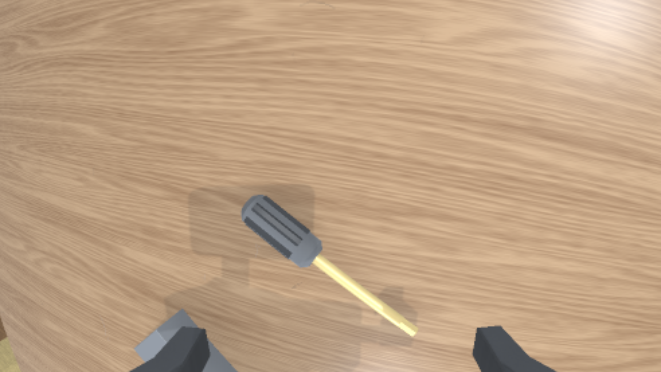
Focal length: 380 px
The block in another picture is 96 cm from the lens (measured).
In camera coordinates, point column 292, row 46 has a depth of 18 cm.
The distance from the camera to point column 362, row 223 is 18 cm.
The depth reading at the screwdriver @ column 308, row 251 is 18 cm.
